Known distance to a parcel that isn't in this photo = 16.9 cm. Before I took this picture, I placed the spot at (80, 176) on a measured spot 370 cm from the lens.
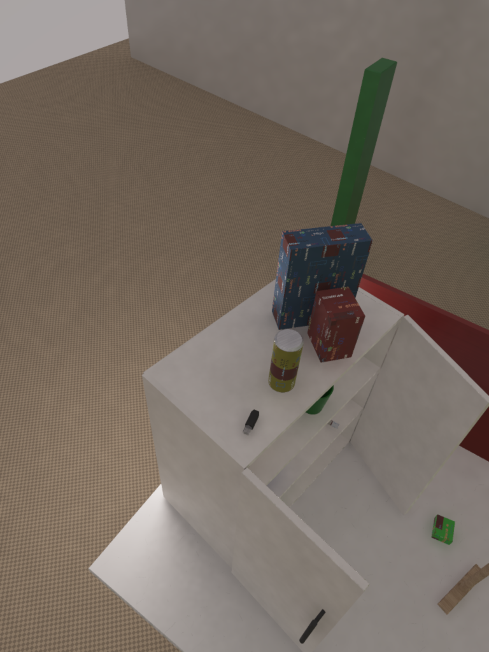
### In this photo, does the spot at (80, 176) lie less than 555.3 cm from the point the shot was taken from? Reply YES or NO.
YES.

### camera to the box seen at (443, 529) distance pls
About 134.4 cm.

